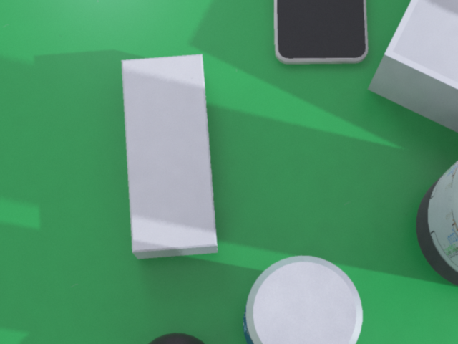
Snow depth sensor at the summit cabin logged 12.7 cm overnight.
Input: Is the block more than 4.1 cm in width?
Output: Yes.
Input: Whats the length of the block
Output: Approximately 13.7 cm.
